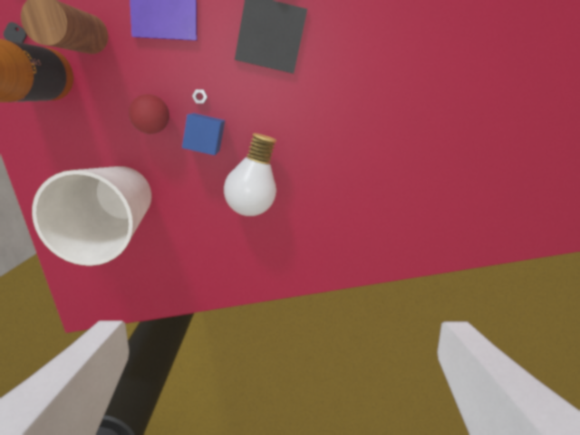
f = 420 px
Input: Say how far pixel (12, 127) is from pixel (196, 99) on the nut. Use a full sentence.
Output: The Euclidean distance from pixel (196, 99) on the nut to pixel (12, 127) measures 0.203m.
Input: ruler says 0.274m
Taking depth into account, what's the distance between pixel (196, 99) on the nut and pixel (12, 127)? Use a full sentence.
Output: The Euclidean distance from pixel (196, 99) on the nut to pixel (12, 127) measures 0.274m.
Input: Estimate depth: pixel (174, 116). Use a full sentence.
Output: Measured from the camera, pixel (174, 116) is 0.613m away.
